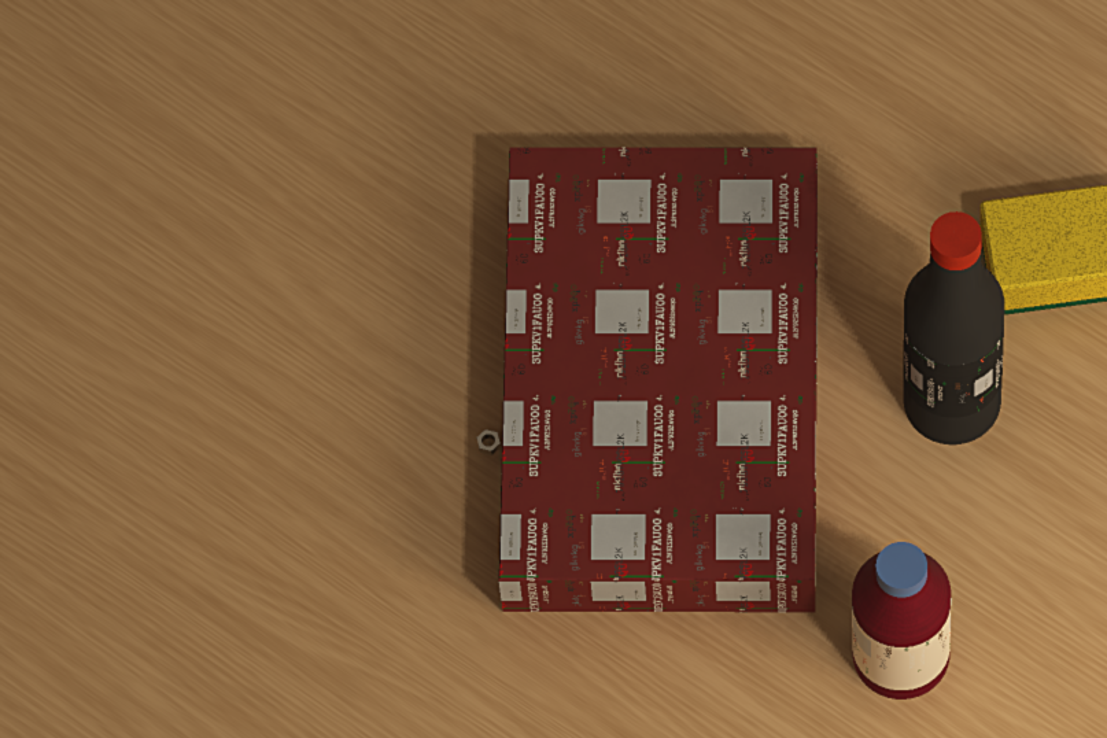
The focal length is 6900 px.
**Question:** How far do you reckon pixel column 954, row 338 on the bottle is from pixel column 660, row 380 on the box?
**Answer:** ~0.2m

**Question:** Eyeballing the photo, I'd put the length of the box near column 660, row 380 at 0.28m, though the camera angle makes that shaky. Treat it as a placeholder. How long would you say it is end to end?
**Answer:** ~0.3m

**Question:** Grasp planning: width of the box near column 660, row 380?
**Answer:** ~0.19m

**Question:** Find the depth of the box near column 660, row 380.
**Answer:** ~4.18m

